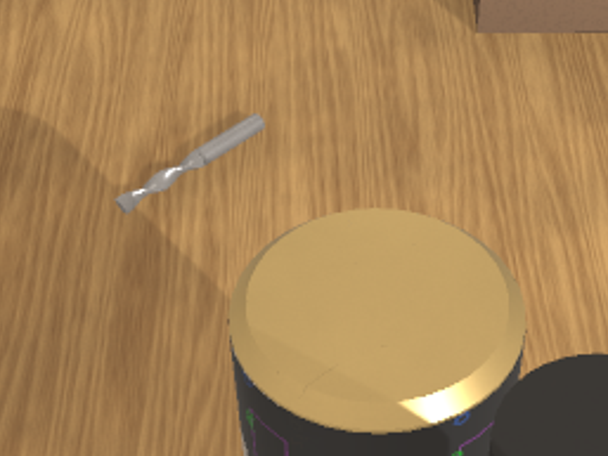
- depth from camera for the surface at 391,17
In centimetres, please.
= 56.1
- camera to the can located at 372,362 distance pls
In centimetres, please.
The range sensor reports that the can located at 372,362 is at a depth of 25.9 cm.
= 25.9
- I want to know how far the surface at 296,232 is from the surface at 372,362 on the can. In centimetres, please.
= 4.3
